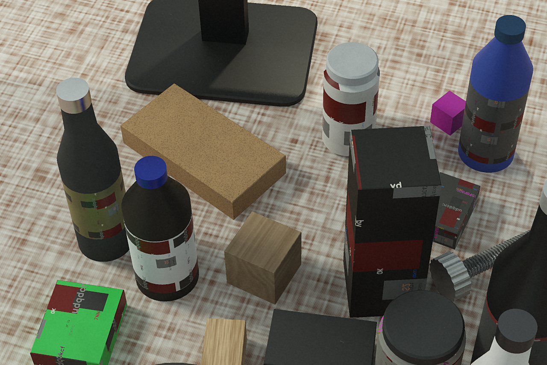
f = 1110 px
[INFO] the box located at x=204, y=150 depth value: 1237 millimetres
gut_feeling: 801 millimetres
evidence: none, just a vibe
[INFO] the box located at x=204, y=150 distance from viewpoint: 1237 millimetres
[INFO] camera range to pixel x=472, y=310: 1136 millimetres
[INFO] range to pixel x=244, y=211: 1222 millimetres
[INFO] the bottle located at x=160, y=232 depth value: 1059 millimetres
